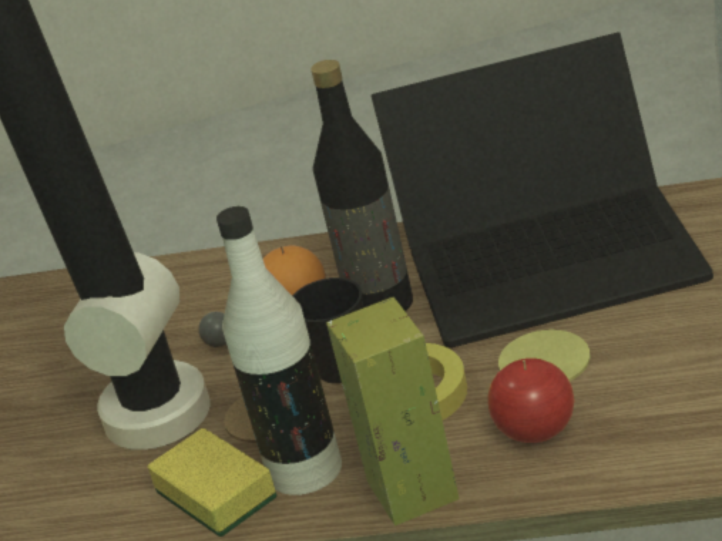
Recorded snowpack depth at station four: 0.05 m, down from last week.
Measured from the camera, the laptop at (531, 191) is 1.89 m away.
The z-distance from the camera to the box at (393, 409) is 1.45 m.
